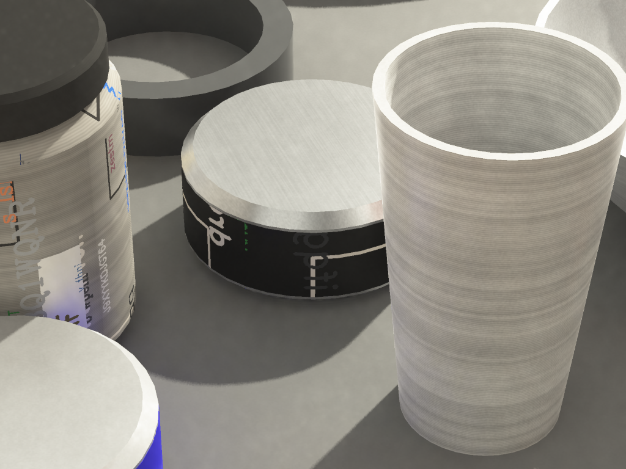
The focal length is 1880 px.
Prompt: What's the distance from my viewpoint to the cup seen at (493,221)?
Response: Measured from the camera, the cup seen at (493,221) is 18.8in away.

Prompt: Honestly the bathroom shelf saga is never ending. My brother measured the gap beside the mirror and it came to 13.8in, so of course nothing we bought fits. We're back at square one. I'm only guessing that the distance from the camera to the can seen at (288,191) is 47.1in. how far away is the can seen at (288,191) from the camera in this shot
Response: Seen from the camera, the can seen at (288,191) lies at a depth of 23in.

